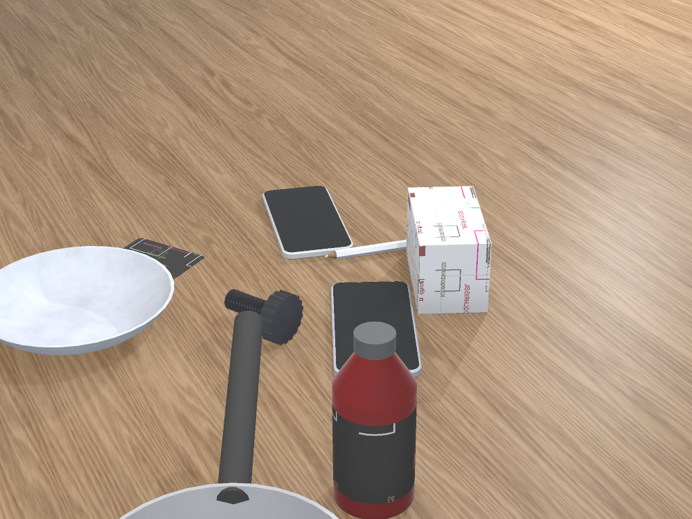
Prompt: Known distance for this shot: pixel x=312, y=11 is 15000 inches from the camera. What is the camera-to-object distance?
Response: It looks closer to 77.8 inches, so I'd double-check that 15000 inches.

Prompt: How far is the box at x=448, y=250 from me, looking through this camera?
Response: Roughly 43.2 inches from the viewpoint.

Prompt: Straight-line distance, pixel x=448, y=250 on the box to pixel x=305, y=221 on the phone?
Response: 9.2 inches

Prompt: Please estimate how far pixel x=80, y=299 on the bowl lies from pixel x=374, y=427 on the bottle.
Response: Just about 16.8 inches.

